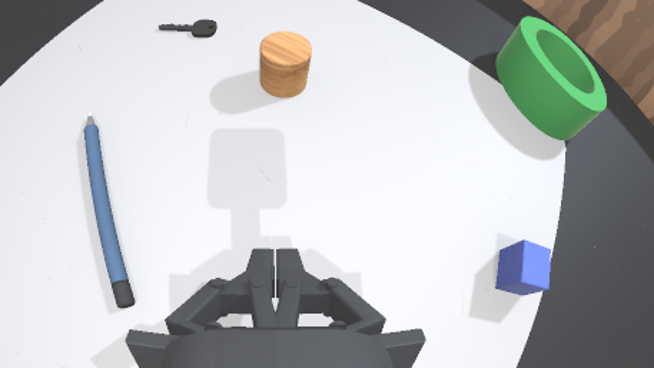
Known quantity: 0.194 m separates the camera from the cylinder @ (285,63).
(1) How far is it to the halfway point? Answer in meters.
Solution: 0.097 m
